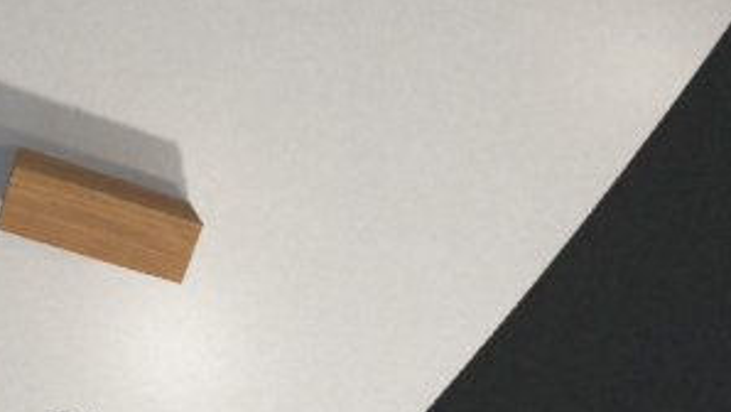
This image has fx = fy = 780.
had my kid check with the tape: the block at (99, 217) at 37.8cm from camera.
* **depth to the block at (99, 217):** 37.8cm
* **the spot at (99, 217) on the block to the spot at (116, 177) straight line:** 5cm
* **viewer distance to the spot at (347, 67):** 45.6cm
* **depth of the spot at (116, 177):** 42.3cm
